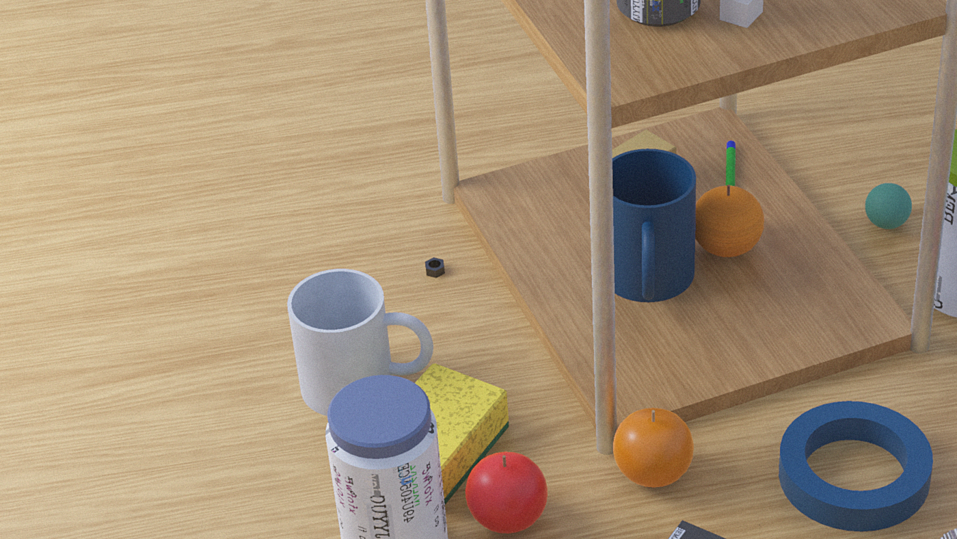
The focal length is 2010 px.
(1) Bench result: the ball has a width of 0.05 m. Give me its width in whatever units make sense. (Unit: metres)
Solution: I'll go with the given 0.05 m.
